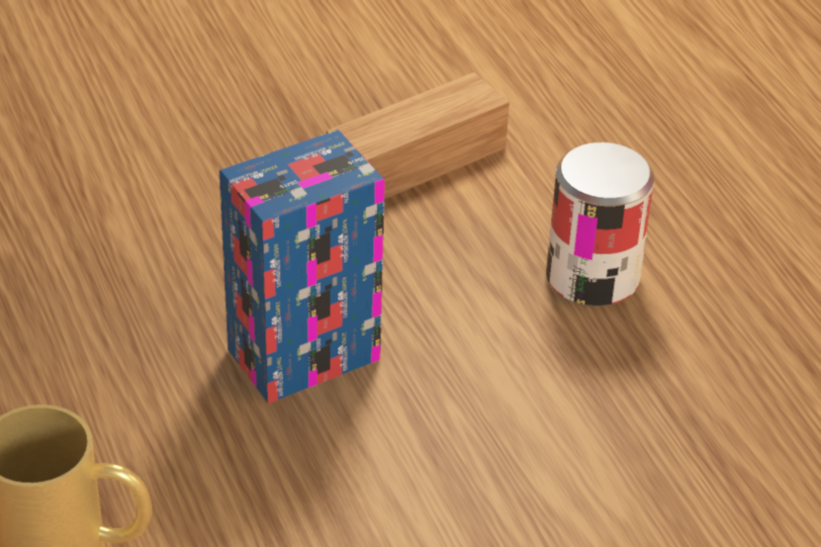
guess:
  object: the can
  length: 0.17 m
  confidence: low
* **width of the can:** 0.07 m
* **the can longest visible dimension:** 0.13 m
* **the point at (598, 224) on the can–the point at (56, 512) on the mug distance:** 0.47 m
